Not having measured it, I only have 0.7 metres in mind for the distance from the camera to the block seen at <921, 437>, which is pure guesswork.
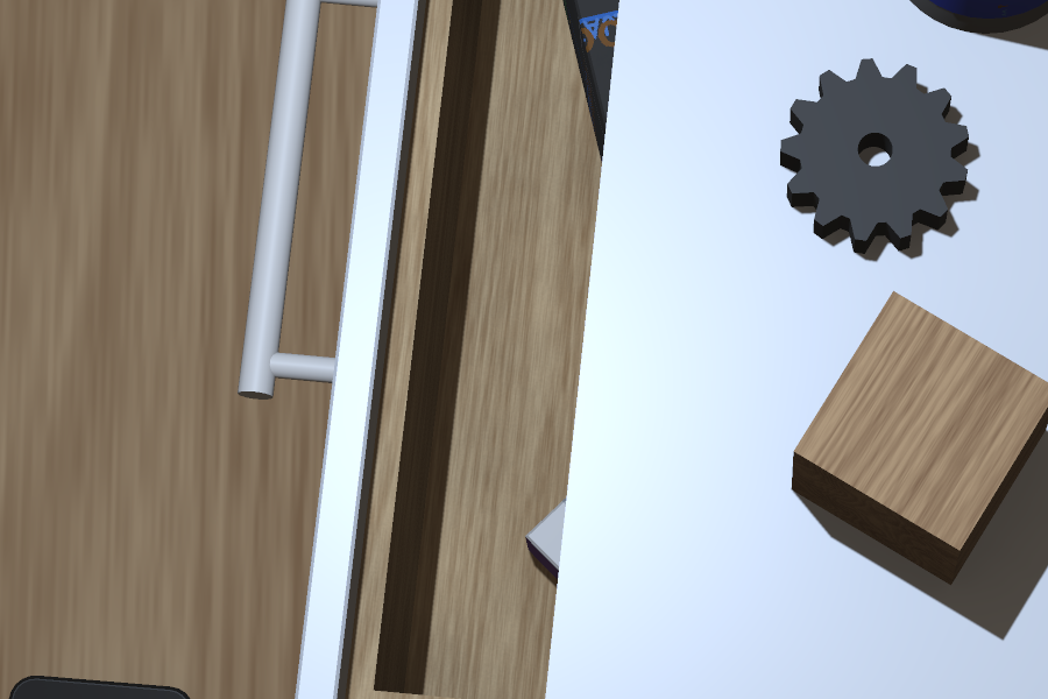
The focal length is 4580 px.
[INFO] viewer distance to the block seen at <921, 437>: 1.3 metres
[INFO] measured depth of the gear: 1.3 metres
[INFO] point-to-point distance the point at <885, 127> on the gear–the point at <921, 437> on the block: 0.1 metres
